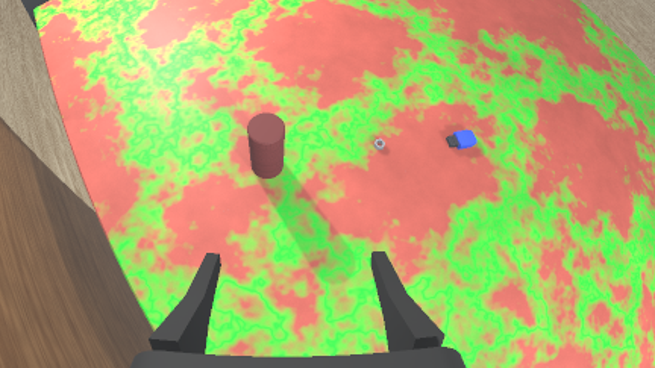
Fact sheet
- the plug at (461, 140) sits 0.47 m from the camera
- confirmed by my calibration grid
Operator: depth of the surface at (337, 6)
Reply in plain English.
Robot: The distance from the camera to the surface at (337, 6) is 0.57 m.
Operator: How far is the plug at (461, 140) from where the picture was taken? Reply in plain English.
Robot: The plug at (461, 140) has a depth from the camera of 0.47 m.
